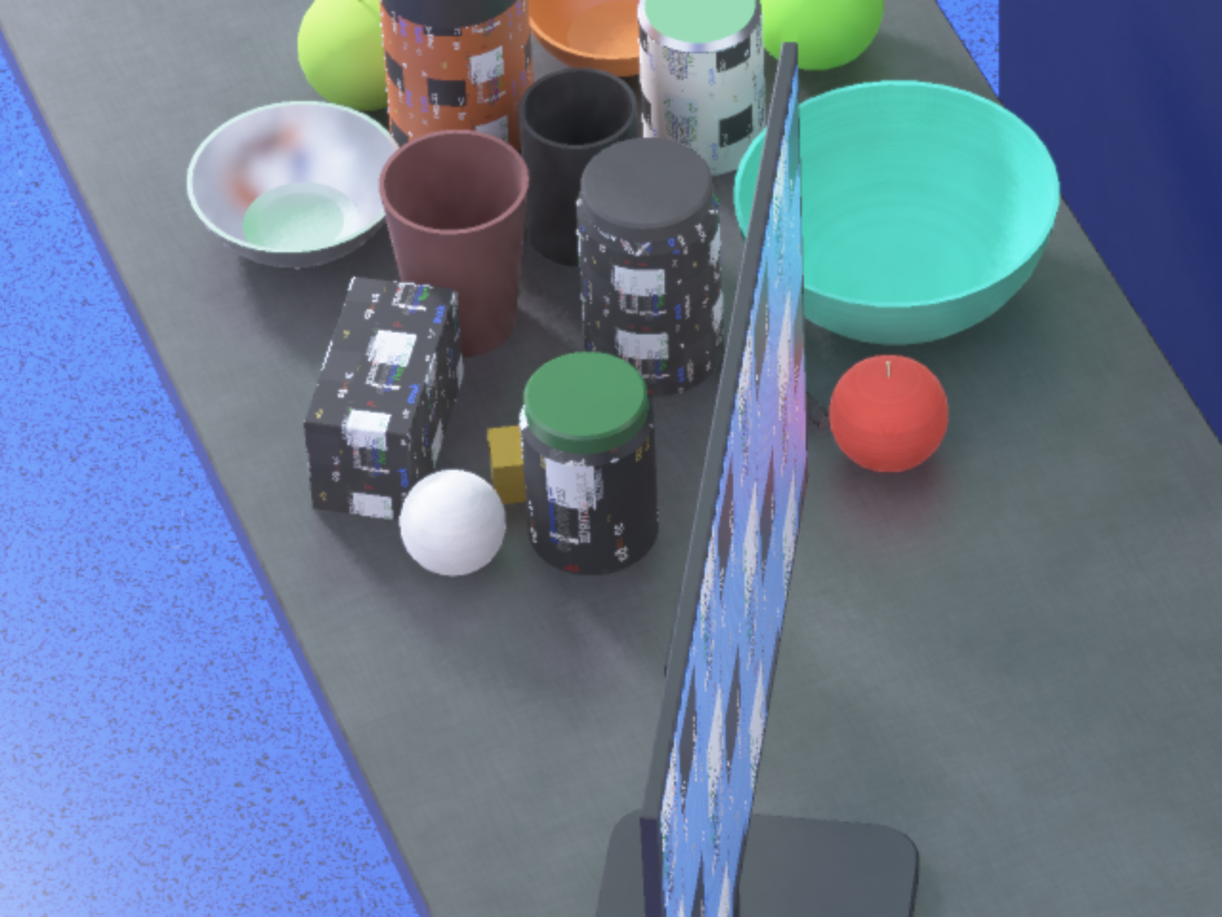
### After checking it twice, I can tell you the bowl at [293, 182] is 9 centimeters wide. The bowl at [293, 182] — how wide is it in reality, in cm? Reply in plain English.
9 centimeters

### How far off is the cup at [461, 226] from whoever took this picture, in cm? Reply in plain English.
The depth is 294 centimeters.

